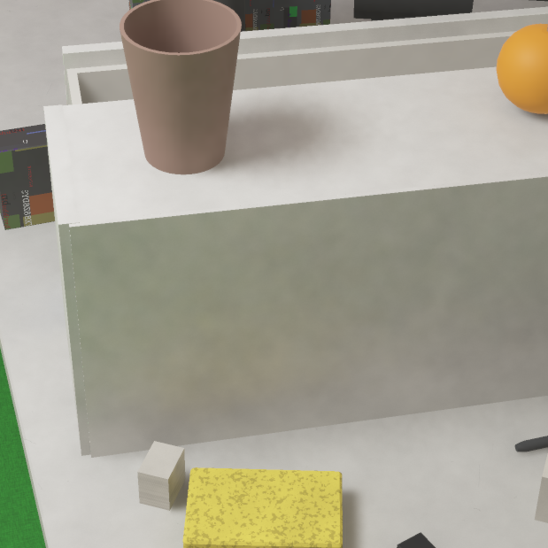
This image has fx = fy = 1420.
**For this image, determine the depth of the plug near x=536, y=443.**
It's 112.7 cm away.

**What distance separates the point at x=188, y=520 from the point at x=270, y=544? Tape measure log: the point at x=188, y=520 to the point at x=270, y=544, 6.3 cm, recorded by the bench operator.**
Straight line: 6.3 cm.

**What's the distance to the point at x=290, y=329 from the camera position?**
It's 107.8 cm away.

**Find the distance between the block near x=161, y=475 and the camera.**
106 cm from the camera.

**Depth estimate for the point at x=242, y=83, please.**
124.2 cm.

